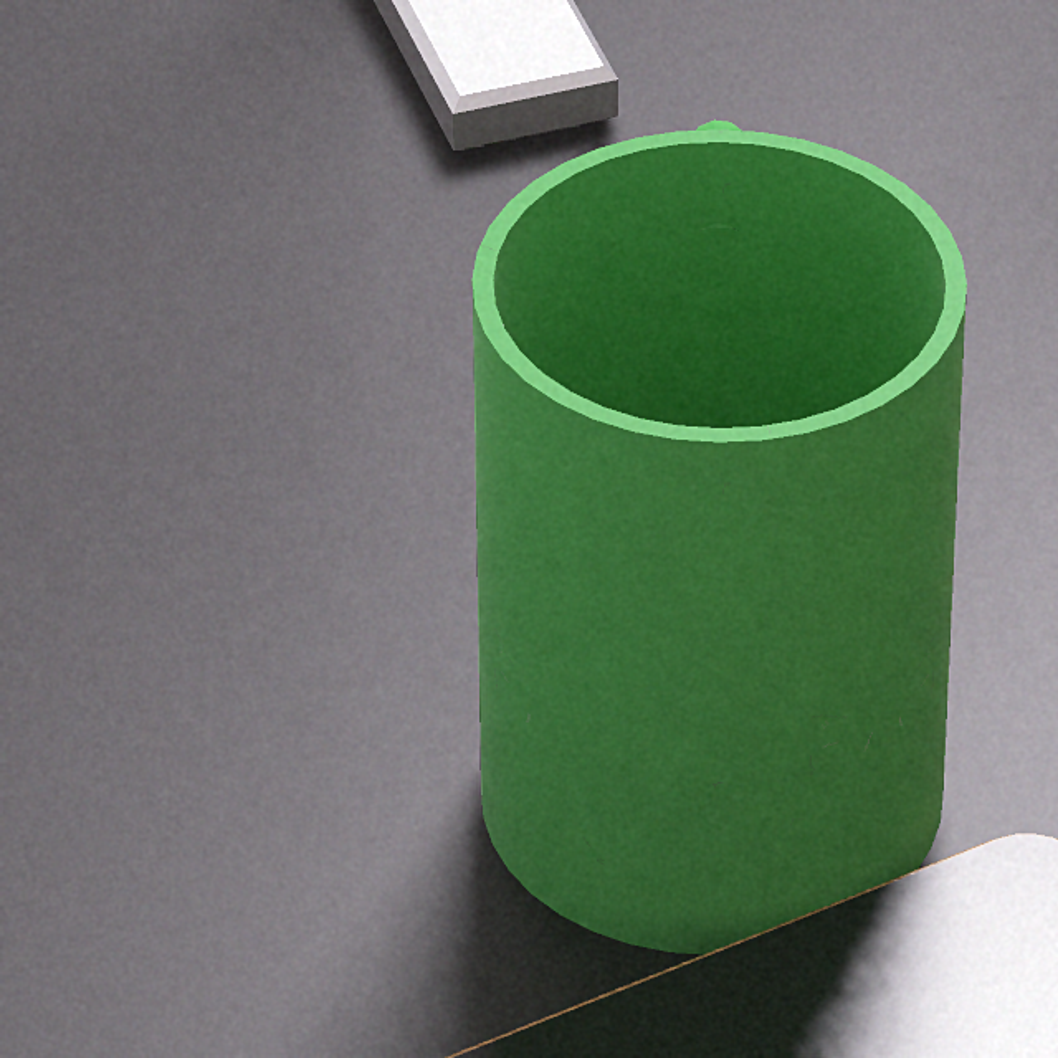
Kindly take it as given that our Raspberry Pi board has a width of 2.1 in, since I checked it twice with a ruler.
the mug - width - 2.8 in
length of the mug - 4.9 in
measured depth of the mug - 37.6 in
